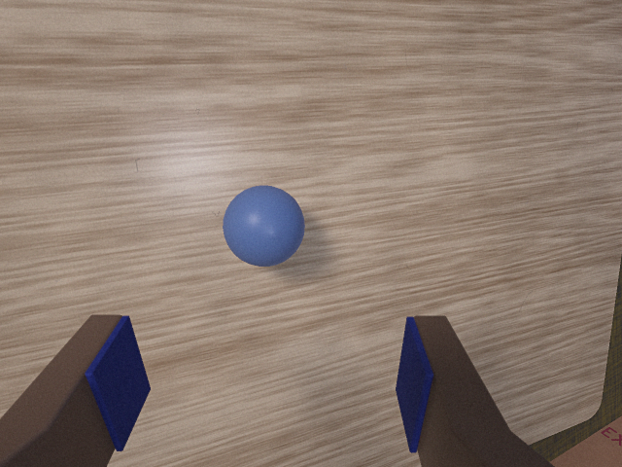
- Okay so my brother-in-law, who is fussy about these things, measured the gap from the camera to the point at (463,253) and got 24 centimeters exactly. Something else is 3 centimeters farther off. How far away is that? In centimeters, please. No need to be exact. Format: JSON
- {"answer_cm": 27}
